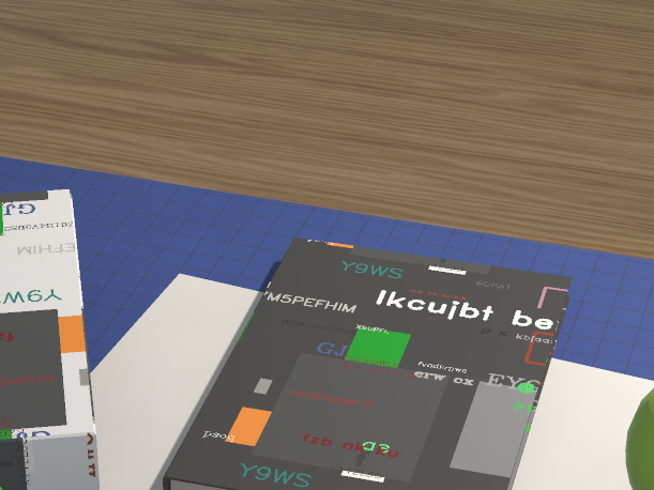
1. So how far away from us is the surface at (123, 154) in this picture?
Roughly 269.4 cm.
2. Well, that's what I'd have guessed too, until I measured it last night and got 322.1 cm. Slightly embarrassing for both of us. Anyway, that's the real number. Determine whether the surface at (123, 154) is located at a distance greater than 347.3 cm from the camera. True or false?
False.
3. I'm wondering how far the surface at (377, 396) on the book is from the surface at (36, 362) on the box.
Roughly 16.7 cm.
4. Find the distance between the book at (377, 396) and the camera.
Roughly 95.5 cm.
